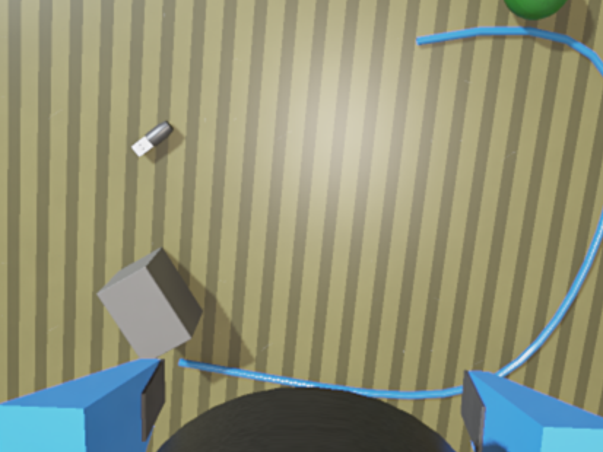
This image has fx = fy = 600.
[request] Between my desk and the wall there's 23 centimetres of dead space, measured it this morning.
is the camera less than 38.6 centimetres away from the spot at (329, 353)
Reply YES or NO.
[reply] NO
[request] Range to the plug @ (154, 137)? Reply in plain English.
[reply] Around 40.6 centimetres.
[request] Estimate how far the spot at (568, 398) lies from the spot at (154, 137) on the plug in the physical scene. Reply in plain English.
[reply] ~36.9 centimetres
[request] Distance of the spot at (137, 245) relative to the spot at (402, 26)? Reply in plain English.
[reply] Looks like 24.4 centimetres.
